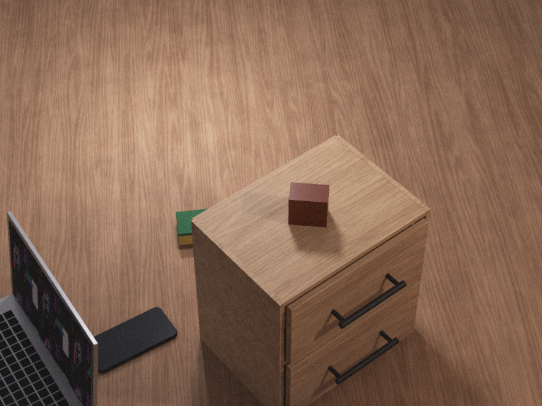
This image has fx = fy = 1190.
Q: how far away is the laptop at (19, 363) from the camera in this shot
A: 2.08 meters.
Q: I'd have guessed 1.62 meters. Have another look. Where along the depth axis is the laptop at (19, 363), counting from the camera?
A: 2.08 meters.
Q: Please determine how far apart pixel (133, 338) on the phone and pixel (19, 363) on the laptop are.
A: 0.2 meters.
